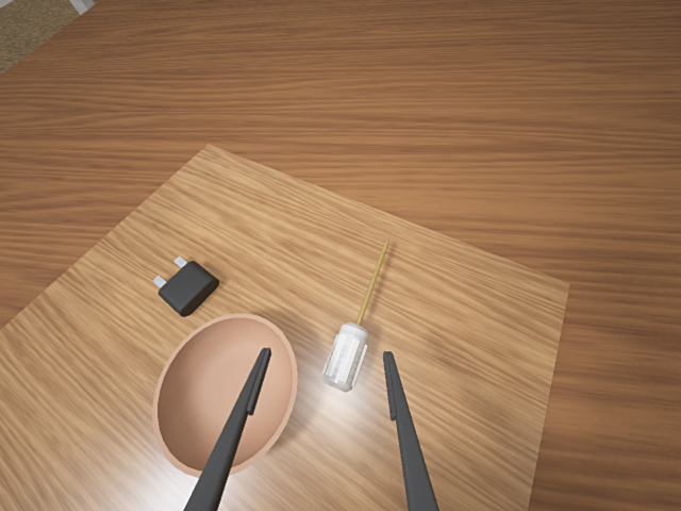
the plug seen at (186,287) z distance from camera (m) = 0.205
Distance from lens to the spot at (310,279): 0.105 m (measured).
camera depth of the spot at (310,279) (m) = 0.105
